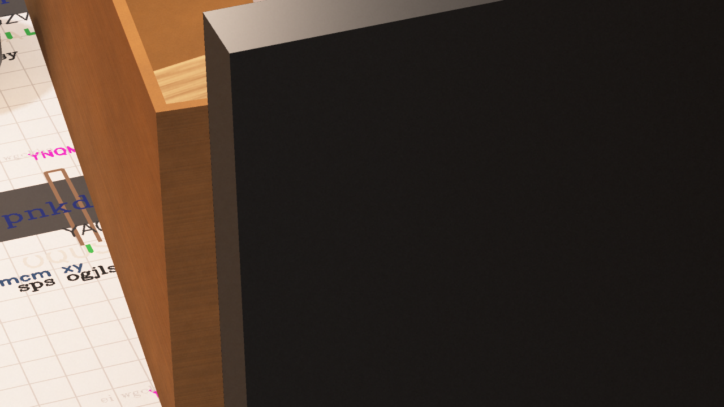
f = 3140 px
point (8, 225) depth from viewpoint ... 148.6 cm.
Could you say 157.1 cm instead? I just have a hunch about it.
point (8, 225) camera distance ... 148.6 cm.
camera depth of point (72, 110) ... 152.4 cm.
